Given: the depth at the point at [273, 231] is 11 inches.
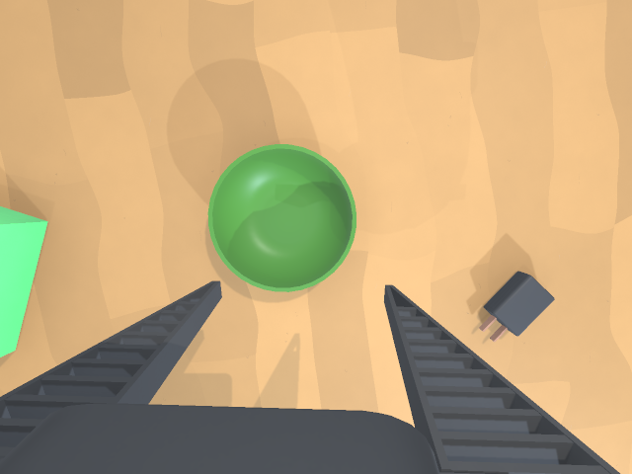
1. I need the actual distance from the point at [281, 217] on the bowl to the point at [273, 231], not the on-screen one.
0.6 inches
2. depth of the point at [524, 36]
10.2 inches
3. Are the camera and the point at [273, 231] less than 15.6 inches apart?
yes
